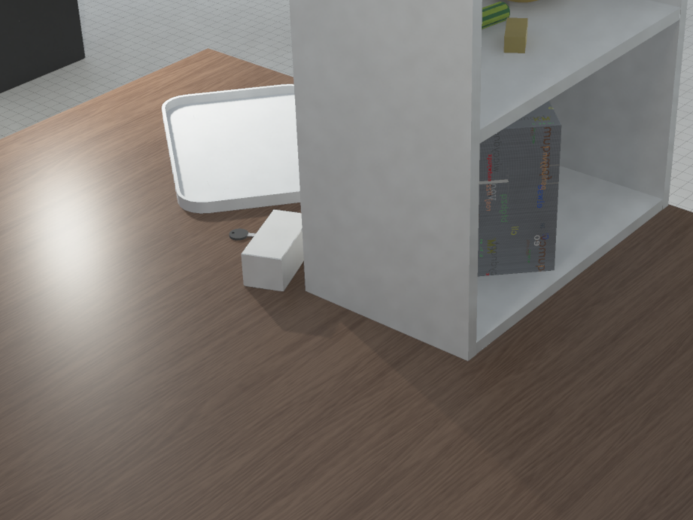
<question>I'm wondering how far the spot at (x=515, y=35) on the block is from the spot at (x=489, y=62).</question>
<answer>approx 0.04 m</answer>
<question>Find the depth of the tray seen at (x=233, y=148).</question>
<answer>The depth is 1.79 m.</answer>
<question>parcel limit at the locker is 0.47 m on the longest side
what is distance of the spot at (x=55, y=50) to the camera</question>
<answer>Estimated at 3.64 m.</answer>
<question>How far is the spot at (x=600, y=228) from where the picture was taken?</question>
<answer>Roughly 1.57 m.</answer>
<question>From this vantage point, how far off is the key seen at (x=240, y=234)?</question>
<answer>That's 1.61 m.</answer>
